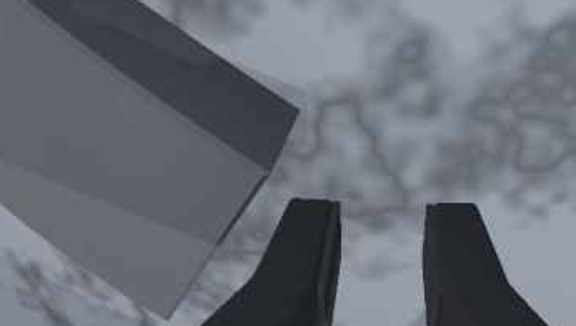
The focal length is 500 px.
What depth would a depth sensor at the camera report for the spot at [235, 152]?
About 8.8cm.
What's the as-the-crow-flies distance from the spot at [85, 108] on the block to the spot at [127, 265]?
About 3.8cm.
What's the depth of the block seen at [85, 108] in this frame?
About 9.1cm.
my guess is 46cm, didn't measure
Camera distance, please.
About 9.1cm.
